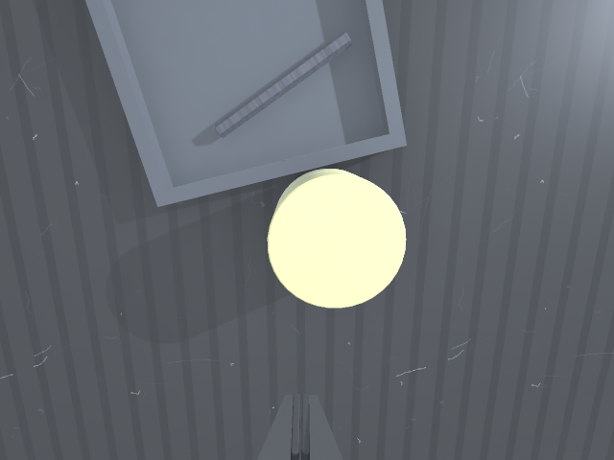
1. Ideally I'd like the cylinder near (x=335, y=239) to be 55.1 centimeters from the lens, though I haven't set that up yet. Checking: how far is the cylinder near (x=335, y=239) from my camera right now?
About 12.7 centimeters
